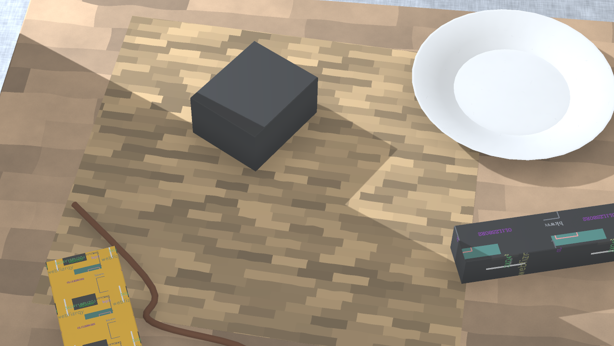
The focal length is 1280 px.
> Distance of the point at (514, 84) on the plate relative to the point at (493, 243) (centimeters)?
~25.8 cm
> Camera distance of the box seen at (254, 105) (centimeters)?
~137.9 cm
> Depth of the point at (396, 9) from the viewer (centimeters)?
~155.8 cm
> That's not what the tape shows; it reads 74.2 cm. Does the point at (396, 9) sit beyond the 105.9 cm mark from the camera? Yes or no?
No
